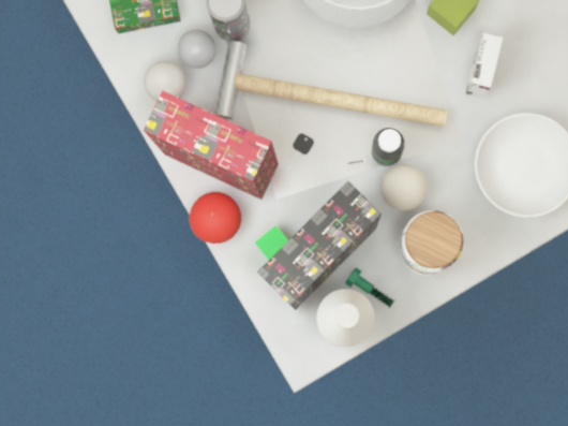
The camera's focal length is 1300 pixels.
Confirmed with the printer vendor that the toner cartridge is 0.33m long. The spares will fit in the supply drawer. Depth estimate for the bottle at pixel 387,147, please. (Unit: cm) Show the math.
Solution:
Actual span ≈ 4.4 cm
Endpoints: (372, 144), (402, 150)
Span in the image = sqrt((402 - 372)^2 + (150 - 144)^2) = 31 px
Depth = focal length * actual span / span in the image = 1300 * 4.4 / 31 = 184.5 cm
